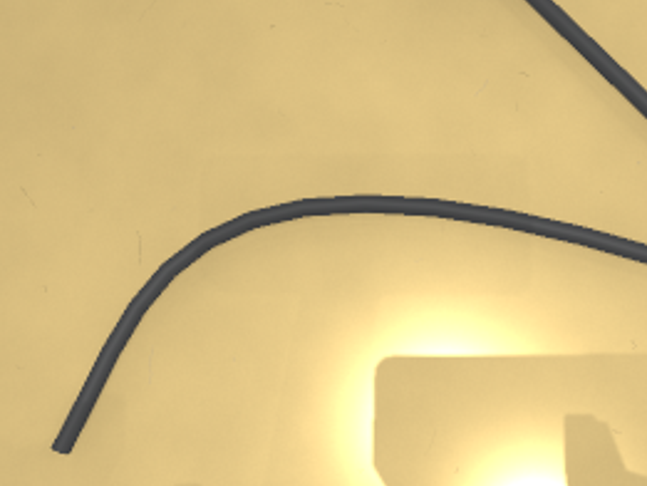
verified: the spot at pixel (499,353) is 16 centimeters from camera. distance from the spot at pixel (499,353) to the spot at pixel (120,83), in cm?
14 centimeters

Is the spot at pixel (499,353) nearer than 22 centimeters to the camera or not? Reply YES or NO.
YES

